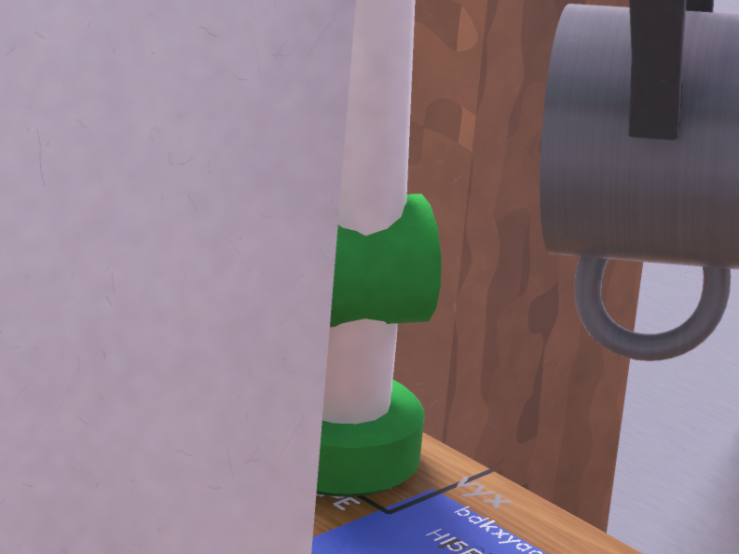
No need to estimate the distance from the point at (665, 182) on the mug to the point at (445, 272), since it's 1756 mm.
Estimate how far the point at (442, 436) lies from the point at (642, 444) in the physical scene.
894 mm.
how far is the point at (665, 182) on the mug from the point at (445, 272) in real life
1756 mm.
